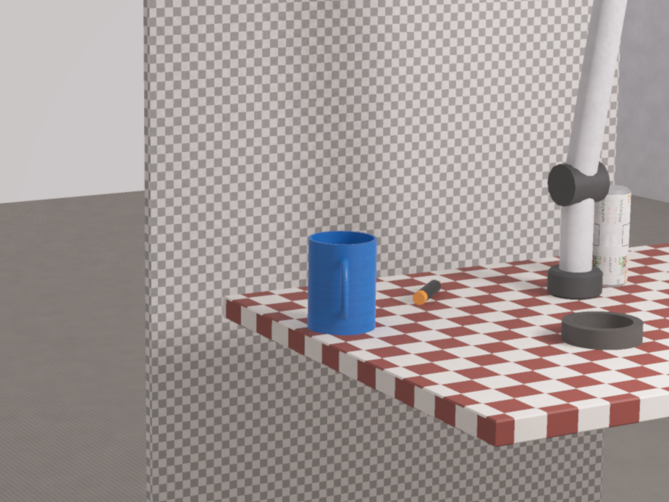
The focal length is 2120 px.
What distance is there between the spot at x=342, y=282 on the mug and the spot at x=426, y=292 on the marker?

~0.24 metres

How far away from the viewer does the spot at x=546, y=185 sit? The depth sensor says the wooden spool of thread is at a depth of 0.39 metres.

~3.29 metres

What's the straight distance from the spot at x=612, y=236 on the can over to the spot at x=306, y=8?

~0.55 metres

